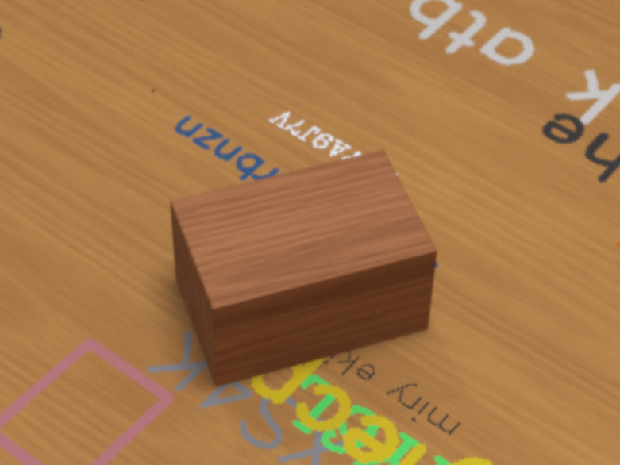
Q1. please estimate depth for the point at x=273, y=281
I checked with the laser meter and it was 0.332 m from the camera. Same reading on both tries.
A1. 0.332 m

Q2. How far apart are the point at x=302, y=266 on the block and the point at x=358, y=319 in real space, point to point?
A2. 0.021 m

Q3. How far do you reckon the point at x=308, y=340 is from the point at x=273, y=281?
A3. 0.021 m

